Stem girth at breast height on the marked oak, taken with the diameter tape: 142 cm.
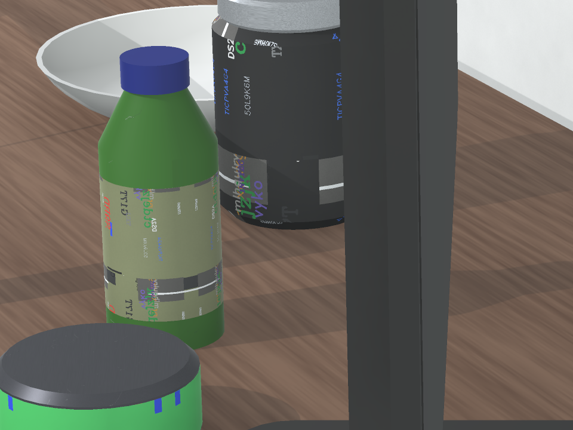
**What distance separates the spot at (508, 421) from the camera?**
132 cm

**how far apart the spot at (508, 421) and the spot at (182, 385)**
13 cm

